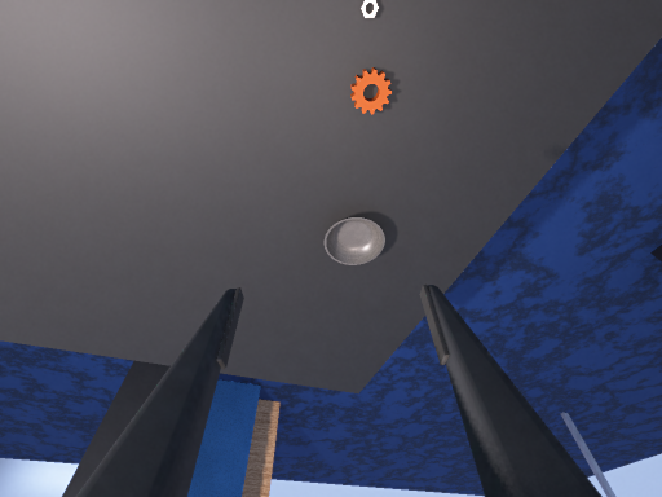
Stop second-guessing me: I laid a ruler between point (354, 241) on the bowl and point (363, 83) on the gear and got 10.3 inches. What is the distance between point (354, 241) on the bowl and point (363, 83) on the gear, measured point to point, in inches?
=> It comes to 10.3 inches.
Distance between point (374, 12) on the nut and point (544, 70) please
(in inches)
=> I get 9.2 inches.
